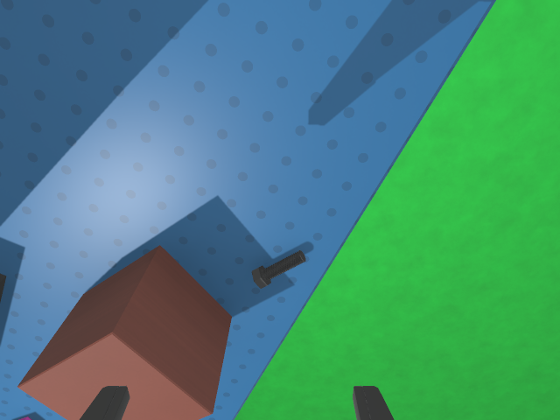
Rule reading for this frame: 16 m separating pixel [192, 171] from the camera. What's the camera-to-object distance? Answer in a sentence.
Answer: Roughly 16.1cm. The 16 m figure must have the wrong number or unit.
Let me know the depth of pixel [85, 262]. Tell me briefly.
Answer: Around 18.7cm.
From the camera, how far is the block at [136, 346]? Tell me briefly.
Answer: Close to 13.9cm.
